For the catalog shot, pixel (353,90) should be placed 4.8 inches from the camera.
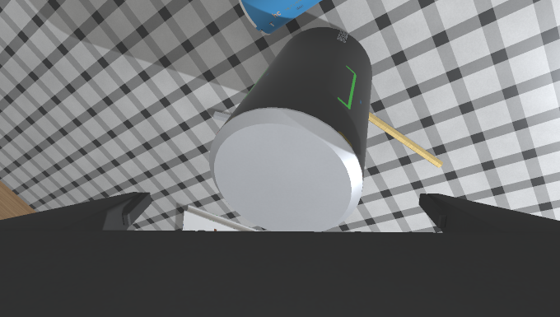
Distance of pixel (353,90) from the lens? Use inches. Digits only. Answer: 6.3
